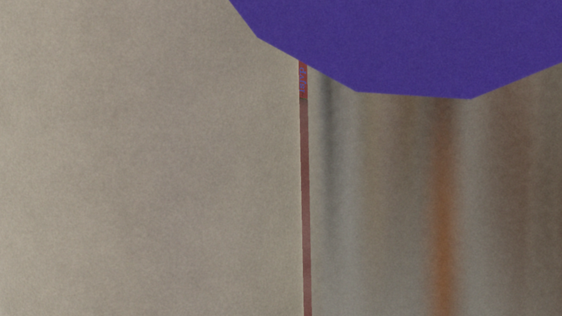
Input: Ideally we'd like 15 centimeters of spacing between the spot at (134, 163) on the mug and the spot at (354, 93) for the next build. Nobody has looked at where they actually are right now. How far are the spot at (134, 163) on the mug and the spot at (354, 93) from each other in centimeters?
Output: about 13 centimeters
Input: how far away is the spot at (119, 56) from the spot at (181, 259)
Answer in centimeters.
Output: about 5 centimeters
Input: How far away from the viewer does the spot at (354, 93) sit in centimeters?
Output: about 19 centimeters
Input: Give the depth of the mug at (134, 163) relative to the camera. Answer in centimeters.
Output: about 32 centimeters
